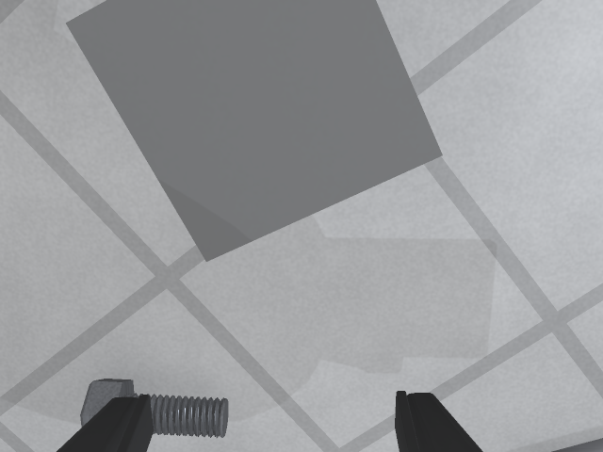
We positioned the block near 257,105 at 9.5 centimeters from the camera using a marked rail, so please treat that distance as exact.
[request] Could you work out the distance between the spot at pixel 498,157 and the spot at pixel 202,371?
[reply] It comes to 8.9 centimeters.
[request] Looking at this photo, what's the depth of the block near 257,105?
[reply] 9.5 centimeters, as you mentioned.
